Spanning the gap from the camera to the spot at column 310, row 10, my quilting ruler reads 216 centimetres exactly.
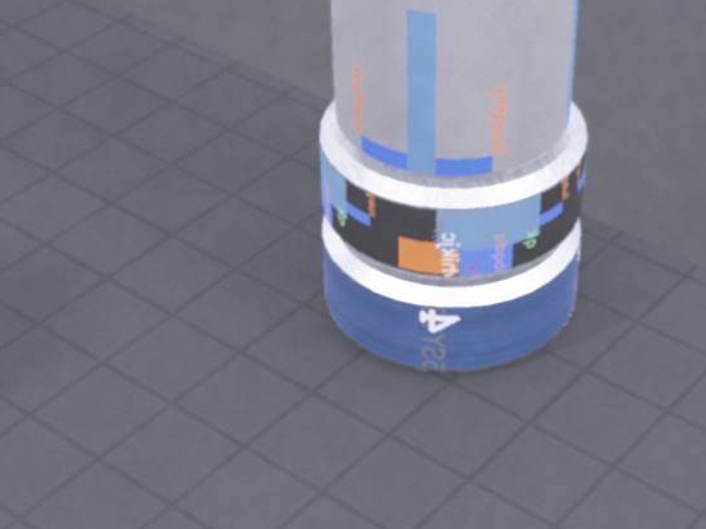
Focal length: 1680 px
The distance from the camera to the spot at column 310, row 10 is 216 centimetres.
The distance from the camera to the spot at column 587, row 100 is 198 centimetres.
